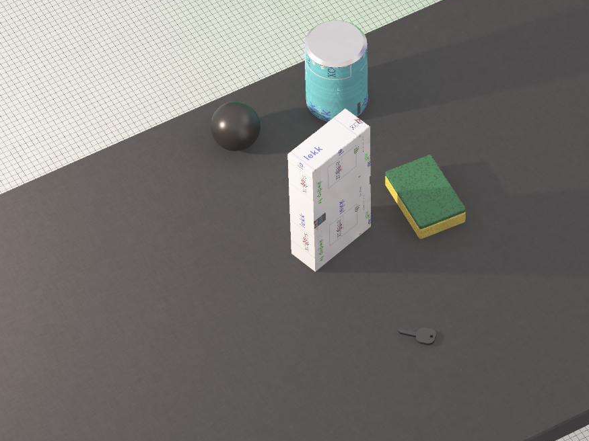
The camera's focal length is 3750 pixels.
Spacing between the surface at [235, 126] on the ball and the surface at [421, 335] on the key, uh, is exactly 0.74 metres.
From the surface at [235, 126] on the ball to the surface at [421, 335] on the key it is 0.74 metres.
